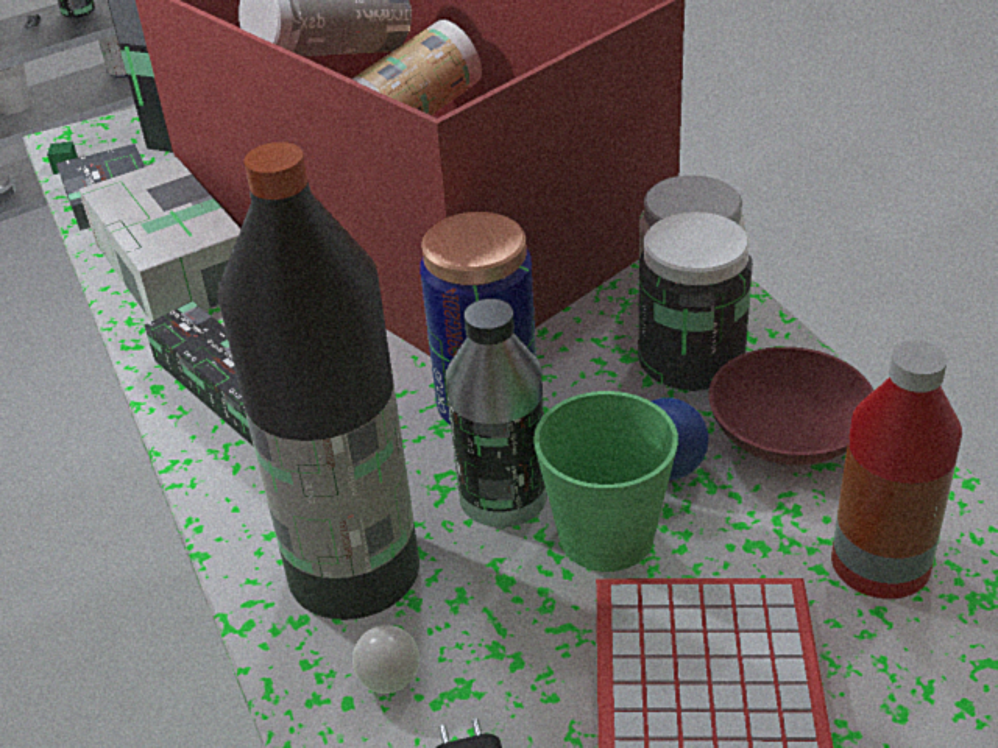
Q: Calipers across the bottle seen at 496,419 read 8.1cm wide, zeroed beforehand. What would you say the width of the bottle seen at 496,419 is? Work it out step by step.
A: Actual span = 8.1 cm (given)
There's nothing to calculate: the width is 8.1 cm.
